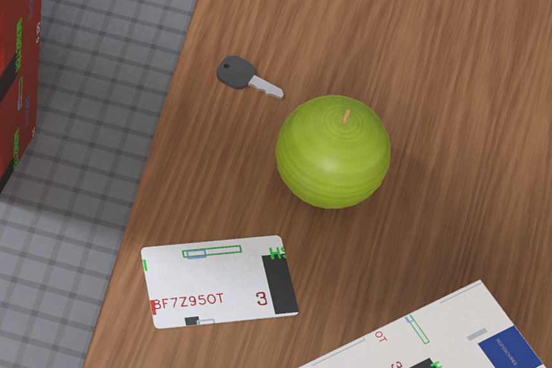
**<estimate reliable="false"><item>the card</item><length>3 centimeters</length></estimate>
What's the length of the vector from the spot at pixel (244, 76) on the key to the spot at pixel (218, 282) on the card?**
The 3D distance between the spot at pixel (244, 76) on the key and the spot at pixel (218, 282) on the card comes to 15 centimeters.

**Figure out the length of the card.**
The span of the card along its longest direction is 9 centimeters.

